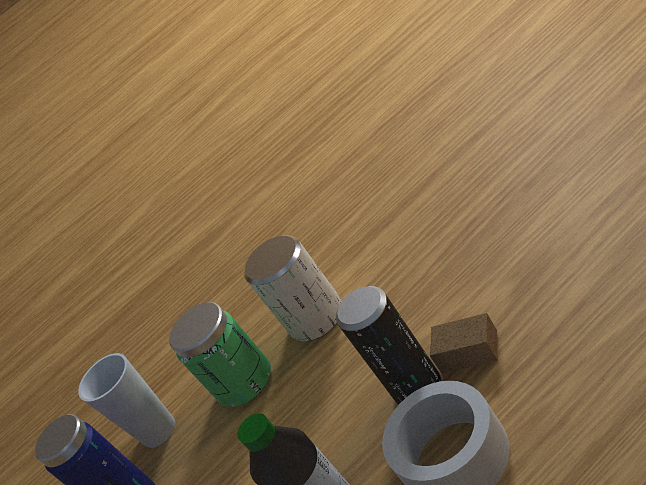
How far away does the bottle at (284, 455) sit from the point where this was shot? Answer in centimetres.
77 cm, roughly.
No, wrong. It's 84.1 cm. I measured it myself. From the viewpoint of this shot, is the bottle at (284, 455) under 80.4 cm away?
no
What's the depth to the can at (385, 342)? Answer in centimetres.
Depth: 91.1 cm.
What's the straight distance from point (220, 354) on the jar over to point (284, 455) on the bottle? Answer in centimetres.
Straight line: 25 cm.
